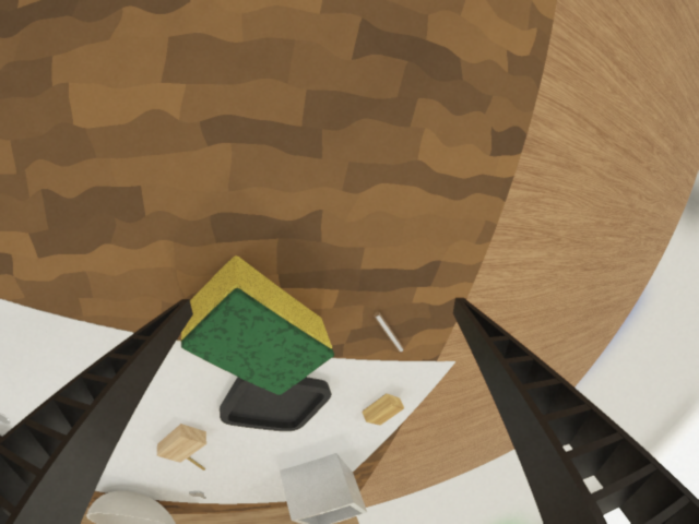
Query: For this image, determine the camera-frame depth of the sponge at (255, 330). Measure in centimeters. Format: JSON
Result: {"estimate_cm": 18.1}
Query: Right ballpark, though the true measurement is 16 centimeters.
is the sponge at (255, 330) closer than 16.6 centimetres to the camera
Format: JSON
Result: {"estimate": true}
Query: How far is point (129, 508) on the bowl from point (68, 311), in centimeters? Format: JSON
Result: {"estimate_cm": 32.7}
